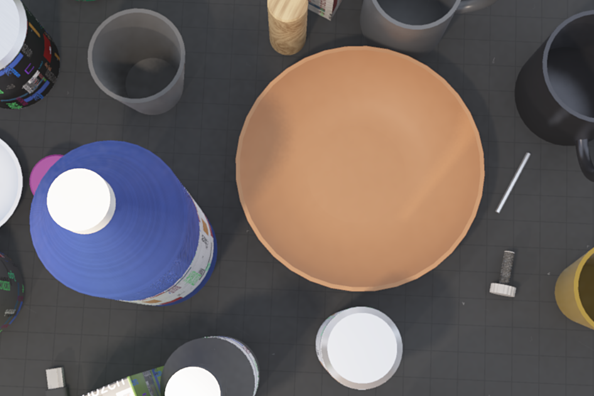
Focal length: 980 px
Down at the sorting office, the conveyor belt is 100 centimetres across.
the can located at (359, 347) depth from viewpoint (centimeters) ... 63.5
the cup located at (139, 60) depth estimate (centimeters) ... 79
